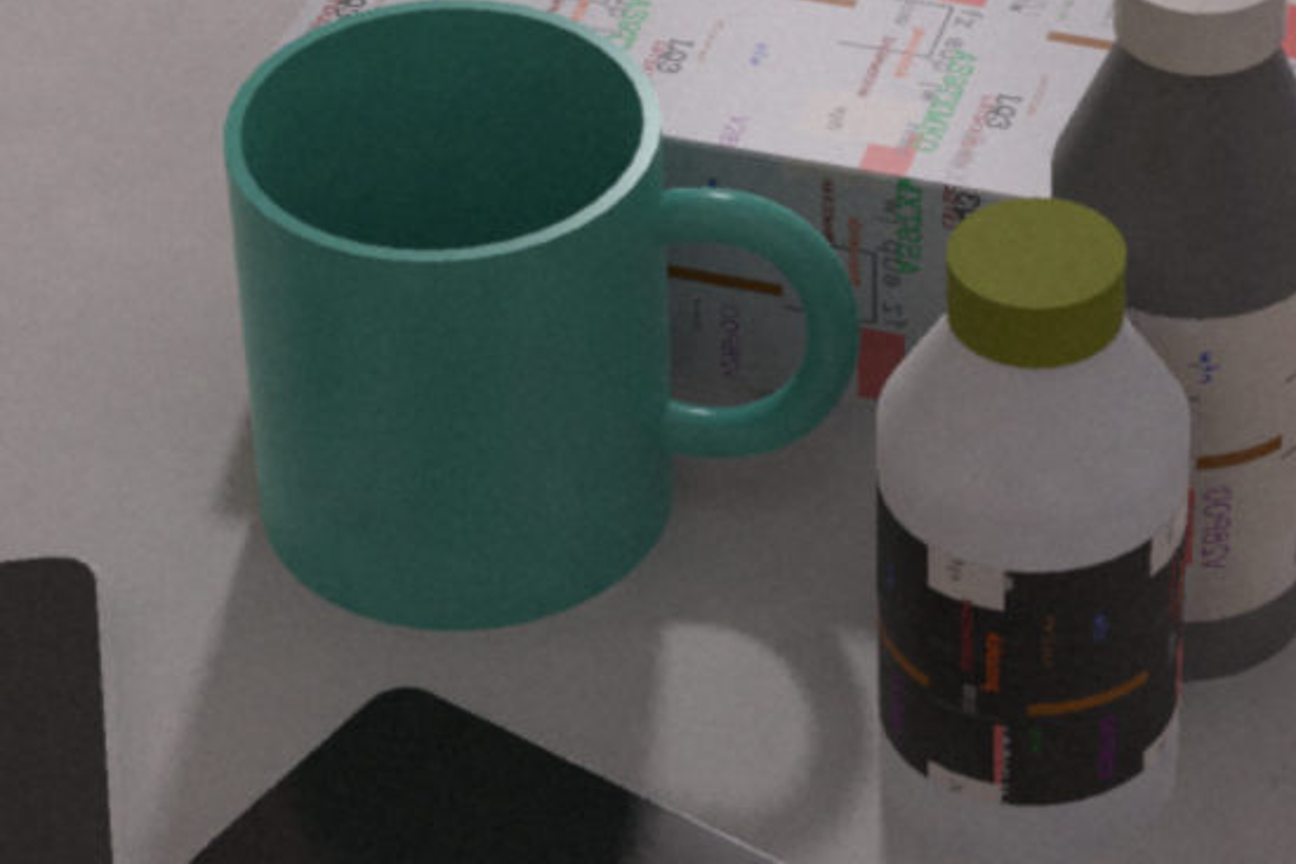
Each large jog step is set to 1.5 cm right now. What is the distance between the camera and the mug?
roughly 95.1 cm
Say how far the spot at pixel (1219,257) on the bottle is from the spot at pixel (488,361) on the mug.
roughly 13.4 cm
